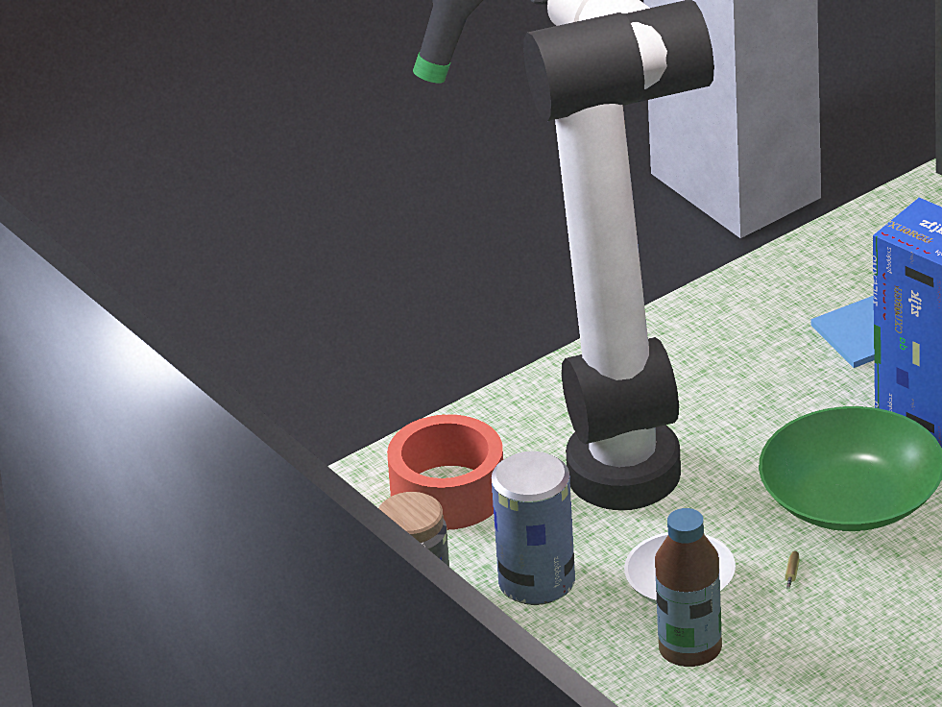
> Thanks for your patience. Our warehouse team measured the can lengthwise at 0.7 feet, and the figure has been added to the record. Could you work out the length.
0.7 feet
